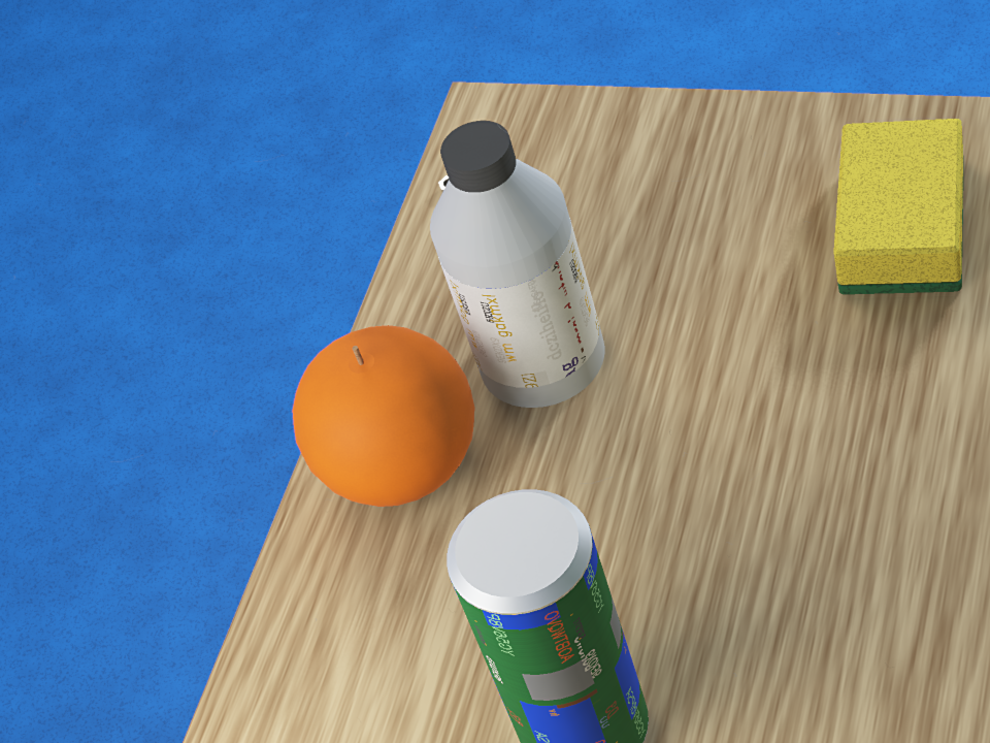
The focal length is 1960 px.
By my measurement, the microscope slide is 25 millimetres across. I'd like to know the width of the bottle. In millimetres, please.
59 millimetres.
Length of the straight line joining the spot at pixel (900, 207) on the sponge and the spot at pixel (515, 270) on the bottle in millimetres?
190 millimetres.
